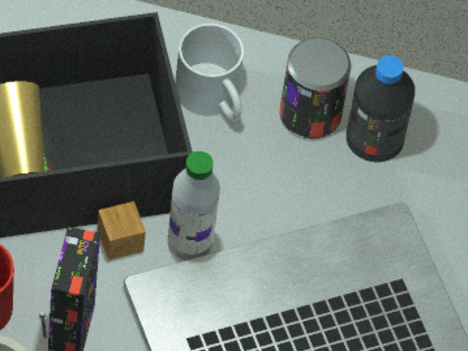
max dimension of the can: 0.12 m.
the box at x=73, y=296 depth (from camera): 3.23 m.
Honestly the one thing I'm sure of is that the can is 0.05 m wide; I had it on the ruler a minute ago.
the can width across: 0.05 m.
